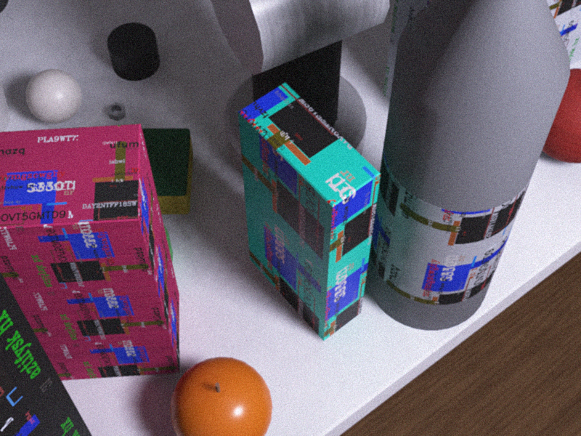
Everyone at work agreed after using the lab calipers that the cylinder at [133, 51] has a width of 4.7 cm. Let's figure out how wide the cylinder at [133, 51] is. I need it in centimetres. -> 4.7
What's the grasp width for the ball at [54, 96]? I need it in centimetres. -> 5.1
